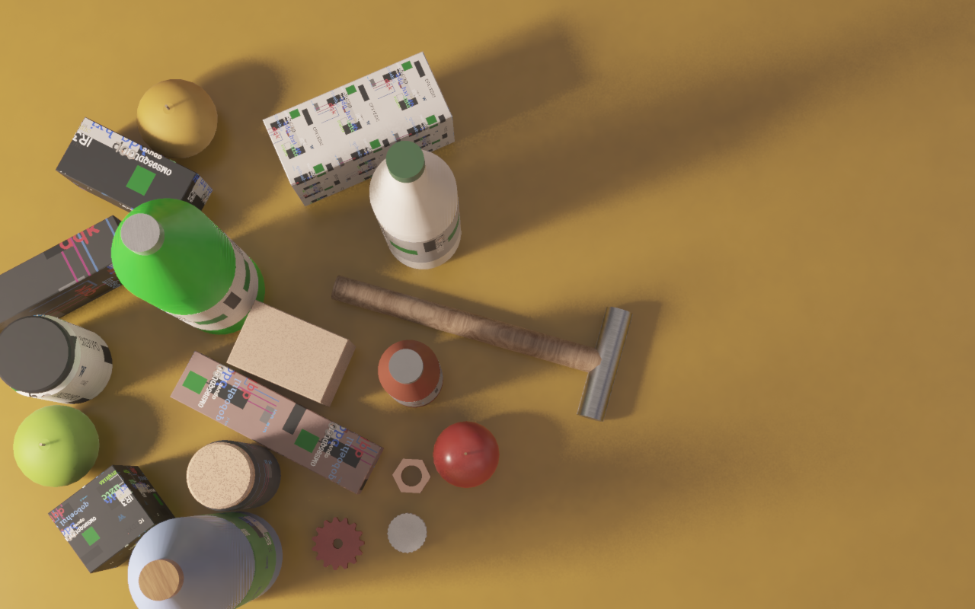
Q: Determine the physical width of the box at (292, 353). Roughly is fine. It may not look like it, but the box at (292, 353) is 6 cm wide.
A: 6 cm
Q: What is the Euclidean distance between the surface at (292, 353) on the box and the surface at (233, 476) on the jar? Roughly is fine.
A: 13 cm
